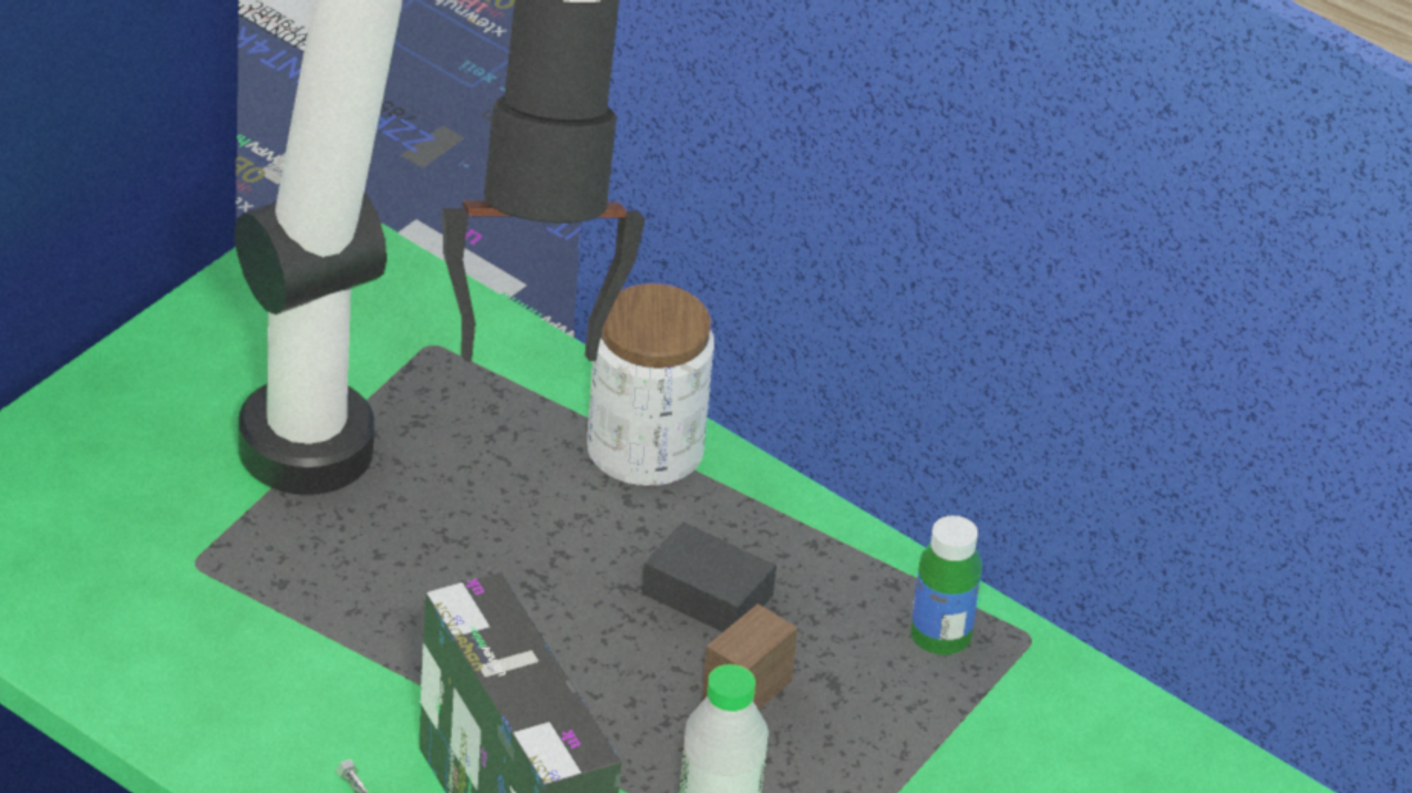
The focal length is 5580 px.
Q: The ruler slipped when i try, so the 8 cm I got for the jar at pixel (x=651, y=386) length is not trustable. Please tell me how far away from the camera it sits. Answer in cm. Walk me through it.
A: Actual size ≈ 14.4 cm
Endpoints: (641, 484), (659, 283)
Apparent size = √((659 - 641)² + (484 - 283)²) = 202 px
Depth = focal length · actual size / apparent size = 5580 · 14.4 / 202 = 397.8 cm
